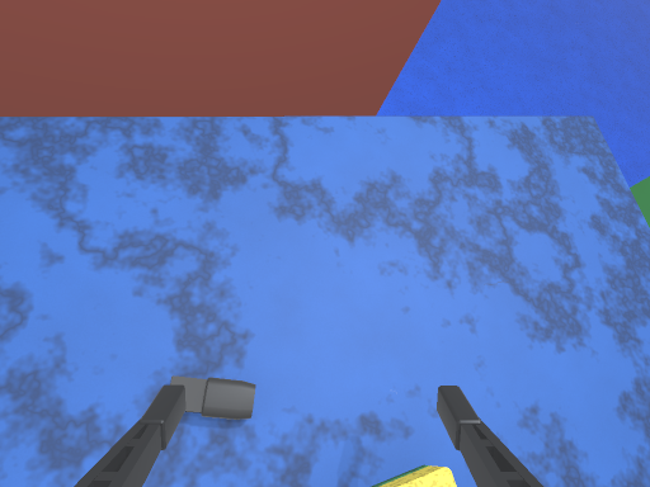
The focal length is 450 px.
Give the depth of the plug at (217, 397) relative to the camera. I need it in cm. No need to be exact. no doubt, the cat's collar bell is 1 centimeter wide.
20 centimeters
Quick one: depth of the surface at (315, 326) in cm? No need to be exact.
24 centimeters
